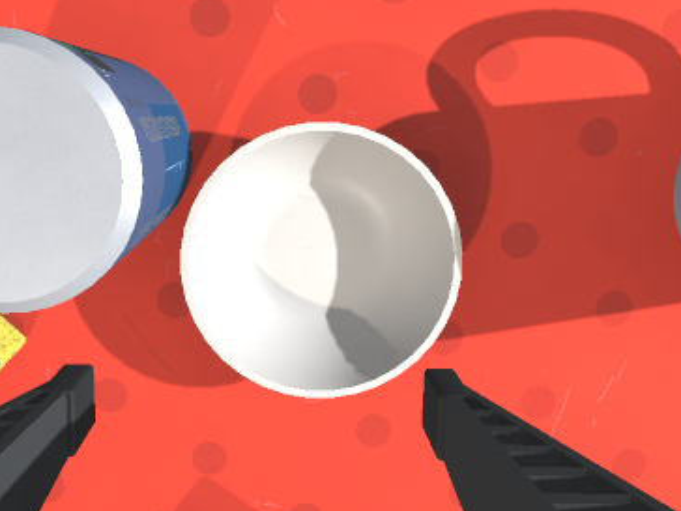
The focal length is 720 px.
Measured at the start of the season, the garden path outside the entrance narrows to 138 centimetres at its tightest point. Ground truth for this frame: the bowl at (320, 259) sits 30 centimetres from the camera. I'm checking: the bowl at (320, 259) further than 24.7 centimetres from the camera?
yes
